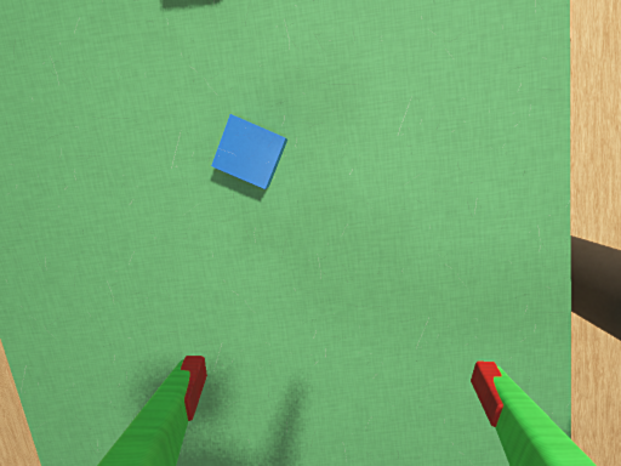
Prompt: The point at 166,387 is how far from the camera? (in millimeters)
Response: 108 millimeters

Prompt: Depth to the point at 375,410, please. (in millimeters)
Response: 390 millimeters

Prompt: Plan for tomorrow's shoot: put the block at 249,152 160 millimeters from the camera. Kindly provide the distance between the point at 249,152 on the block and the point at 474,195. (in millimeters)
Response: 210 millimeters

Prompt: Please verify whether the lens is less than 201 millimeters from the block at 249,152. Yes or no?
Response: no

